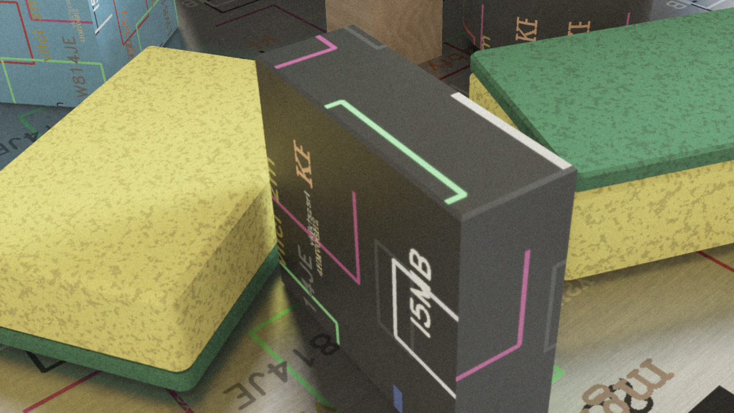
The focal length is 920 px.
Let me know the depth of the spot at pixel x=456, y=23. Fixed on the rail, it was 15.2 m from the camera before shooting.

That 15.2 m doesn't fit this picture. I'd estimate 15.2in.

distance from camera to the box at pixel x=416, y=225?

~7in

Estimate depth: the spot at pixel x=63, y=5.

~12.4in

